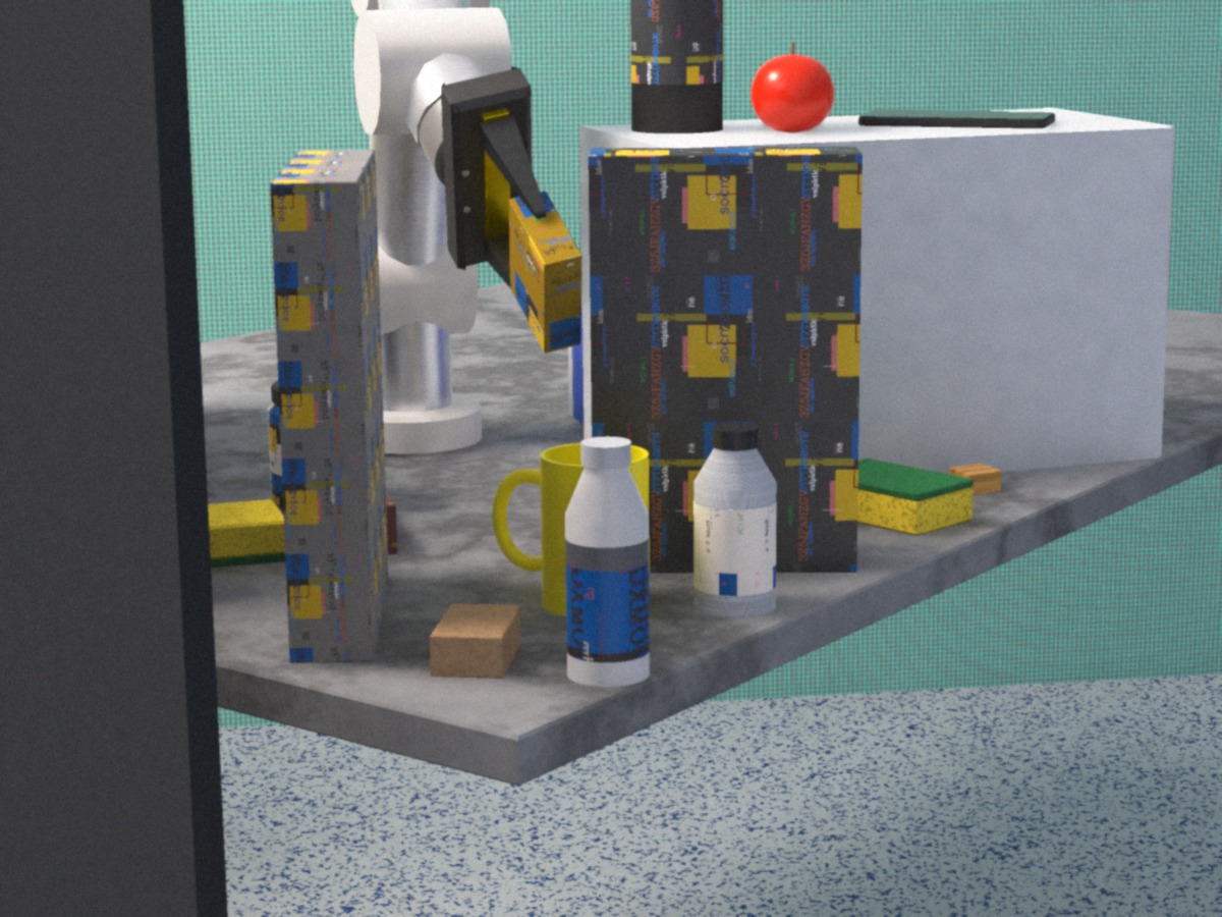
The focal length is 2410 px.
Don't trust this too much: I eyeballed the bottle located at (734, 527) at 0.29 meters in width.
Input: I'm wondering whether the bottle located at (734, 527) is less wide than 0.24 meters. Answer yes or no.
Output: yes
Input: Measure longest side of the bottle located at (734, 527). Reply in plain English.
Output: About 0.13 meters, I think.
